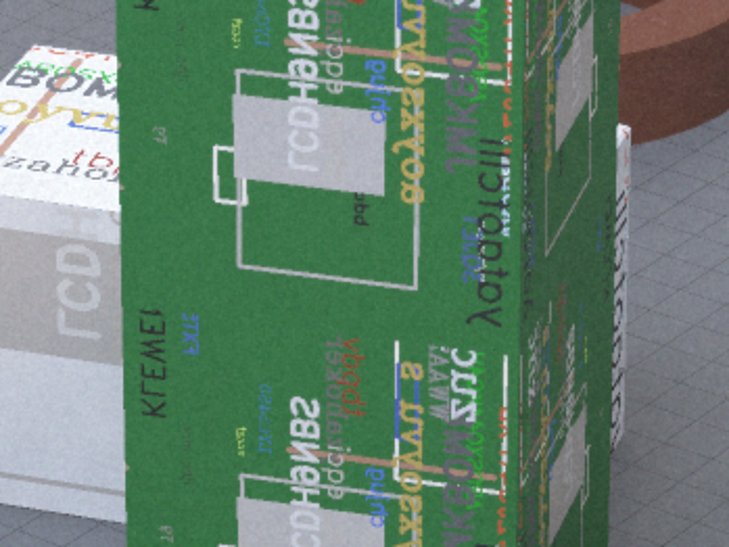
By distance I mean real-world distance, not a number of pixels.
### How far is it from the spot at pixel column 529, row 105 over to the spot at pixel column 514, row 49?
14 millimeters.

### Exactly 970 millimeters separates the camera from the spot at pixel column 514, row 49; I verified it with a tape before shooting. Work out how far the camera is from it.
970 millimeters.

